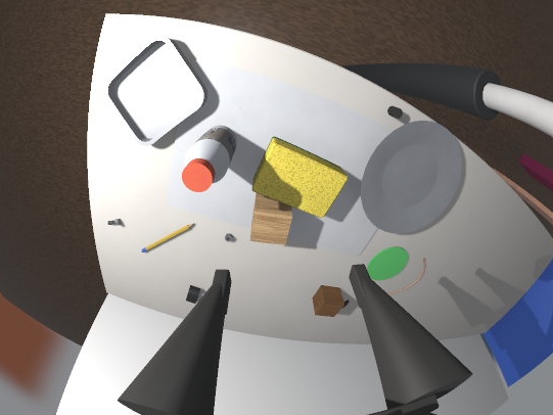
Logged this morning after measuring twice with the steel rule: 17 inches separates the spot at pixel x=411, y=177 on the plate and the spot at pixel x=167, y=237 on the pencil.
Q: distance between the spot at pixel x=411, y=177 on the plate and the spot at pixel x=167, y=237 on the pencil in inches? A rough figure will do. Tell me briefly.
You said it's 17 inches.
